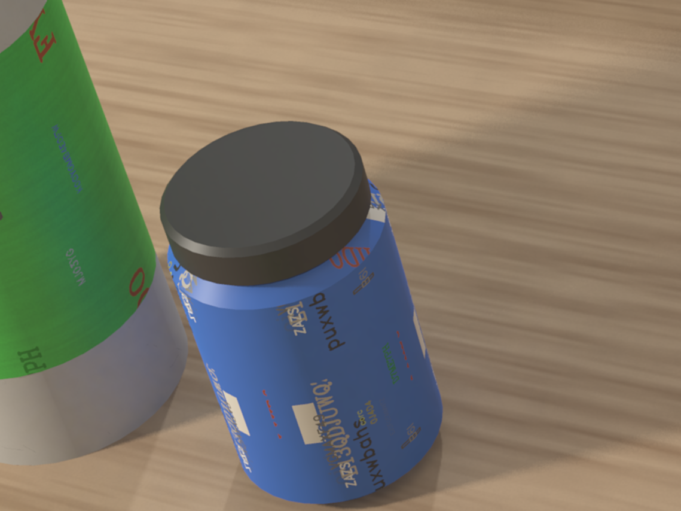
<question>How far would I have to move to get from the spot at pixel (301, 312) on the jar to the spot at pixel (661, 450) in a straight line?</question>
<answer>approx. 12.6cm</answer>
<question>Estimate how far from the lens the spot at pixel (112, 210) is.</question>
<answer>approx. 80.1cm</answer>
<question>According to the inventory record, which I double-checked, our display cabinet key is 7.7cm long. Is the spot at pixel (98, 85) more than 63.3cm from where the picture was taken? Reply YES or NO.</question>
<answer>YES</answer>
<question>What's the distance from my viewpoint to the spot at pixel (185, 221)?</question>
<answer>approx. 73.5cm</answer>
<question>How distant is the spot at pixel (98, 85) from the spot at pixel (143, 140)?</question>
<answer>approx. 4.9cm</answer>
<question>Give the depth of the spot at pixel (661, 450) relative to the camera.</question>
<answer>approx. 77.1cm</answer>
